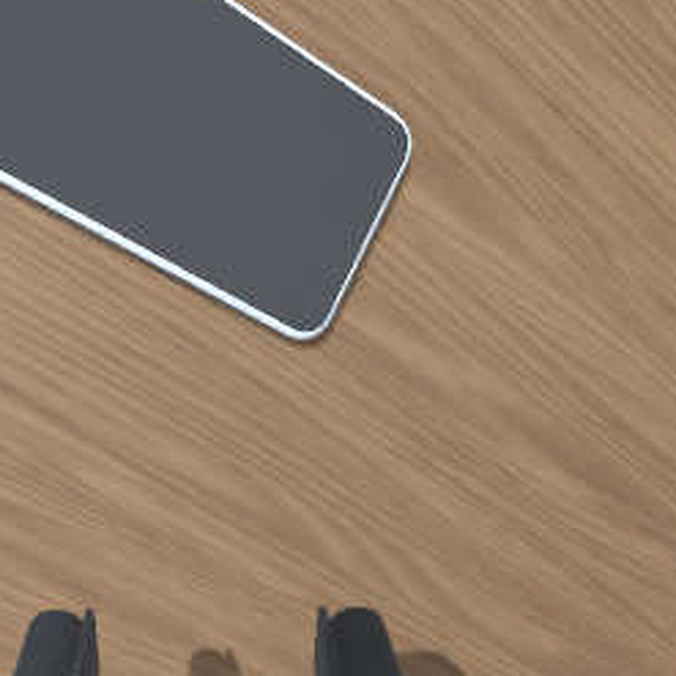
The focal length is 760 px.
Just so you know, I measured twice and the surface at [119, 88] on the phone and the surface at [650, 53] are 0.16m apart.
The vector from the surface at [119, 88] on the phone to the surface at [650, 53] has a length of 0.16m.
